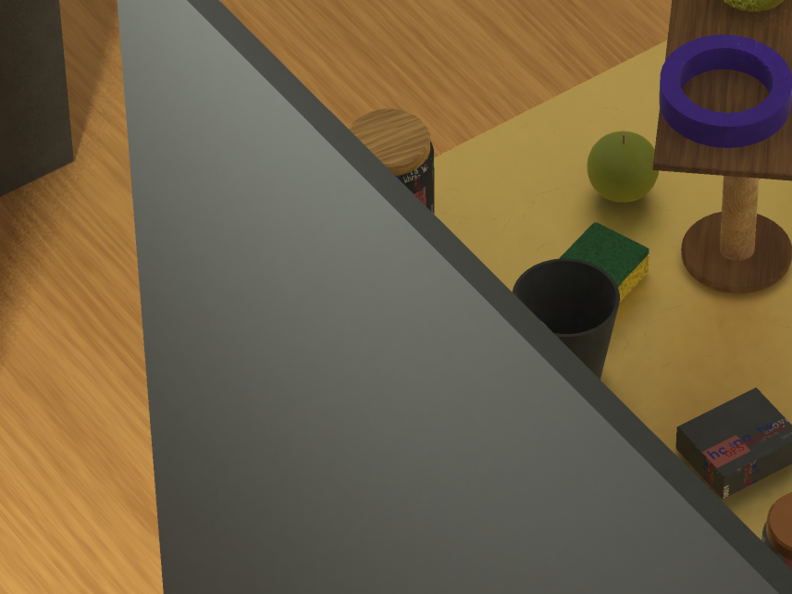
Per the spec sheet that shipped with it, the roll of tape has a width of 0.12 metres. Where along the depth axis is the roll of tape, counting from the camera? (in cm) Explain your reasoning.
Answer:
Physical span ≈ 12.0 cm (from the question)
Endpoints: (660, 91), (791, 91)
Span in pixels = 791 − 660 = 131 px
Focal length ≈ 4590 px
Depth = focal length × physical span / span in pixels = 4590 × 12.0 / 131 = 420.5 cm
